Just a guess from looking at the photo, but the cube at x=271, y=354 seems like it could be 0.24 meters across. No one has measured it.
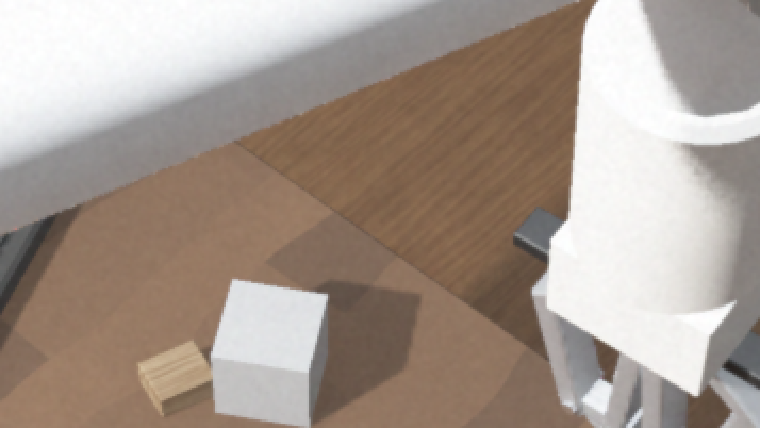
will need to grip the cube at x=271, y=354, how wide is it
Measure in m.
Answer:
0.045 meters
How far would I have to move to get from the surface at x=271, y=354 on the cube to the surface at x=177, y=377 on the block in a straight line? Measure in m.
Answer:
0.047 meters
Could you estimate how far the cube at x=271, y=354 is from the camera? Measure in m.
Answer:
0.887 meters
